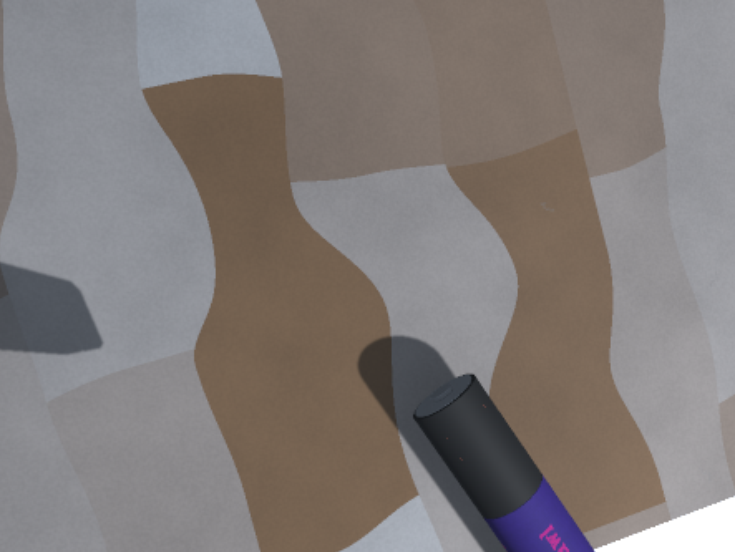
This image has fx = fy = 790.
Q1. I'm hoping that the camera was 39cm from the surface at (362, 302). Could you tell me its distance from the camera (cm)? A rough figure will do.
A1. ~20cm.

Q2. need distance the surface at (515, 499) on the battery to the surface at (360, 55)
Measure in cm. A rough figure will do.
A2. ~12cm.

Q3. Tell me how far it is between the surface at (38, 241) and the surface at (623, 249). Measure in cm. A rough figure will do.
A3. ~15cm.

